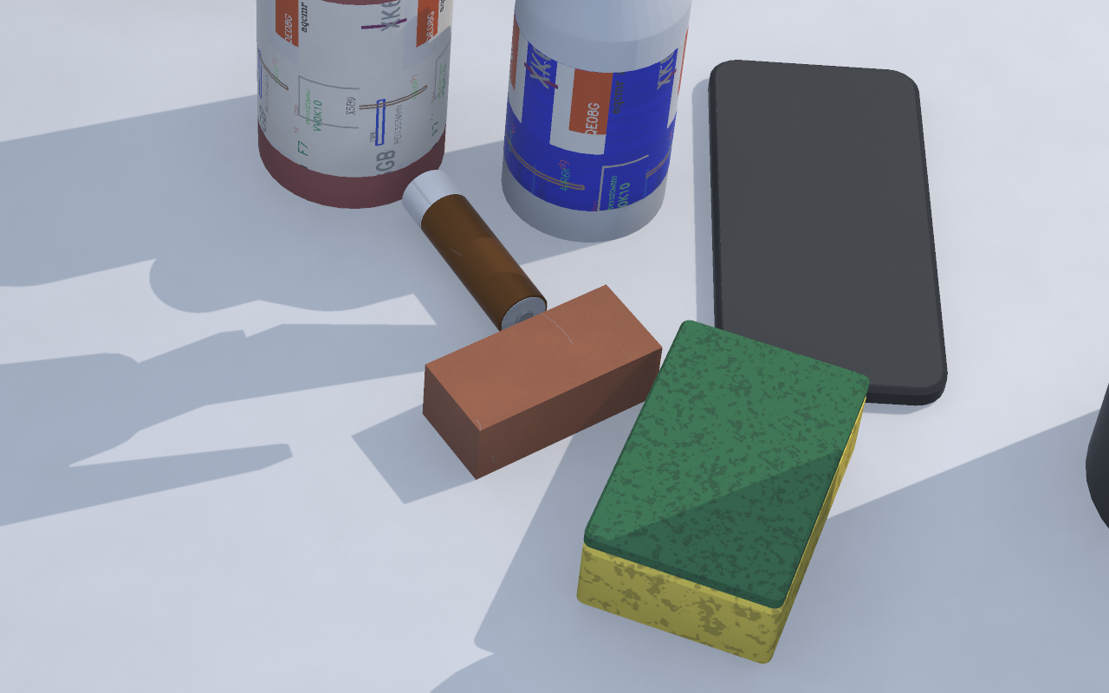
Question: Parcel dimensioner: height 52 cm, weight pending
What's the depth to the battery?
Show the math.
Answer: Real span ≈ 1.8 cm
Edge pixels: (451, 267), (494, 234)
Span in pixels = √((494 − 451)² + (267 − 234)²) = 54 px
Focal length ≈ 2820 px
Distance = focal length × real span / span in pixels = 2820 × 1.8 / 54 = 94.0 cm
